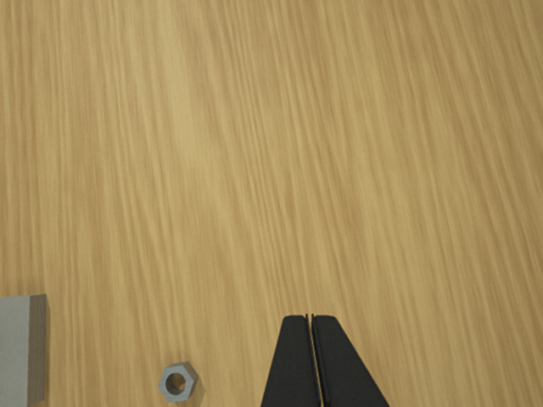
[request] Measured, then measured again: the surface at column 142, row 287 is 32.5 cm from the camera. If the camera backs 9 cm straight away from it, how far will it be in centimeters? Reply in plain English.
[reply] That would be 41.5 cm.
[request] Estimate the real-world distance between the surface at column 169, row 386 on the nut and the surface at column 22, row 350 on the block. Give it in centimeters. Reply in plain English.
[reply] 12.5 cm
